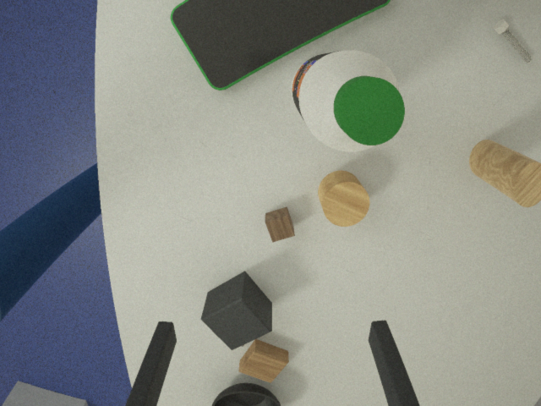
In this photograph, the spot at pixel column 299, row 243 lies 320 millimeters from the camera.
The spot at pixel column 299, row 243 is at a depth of 320 millimeters.
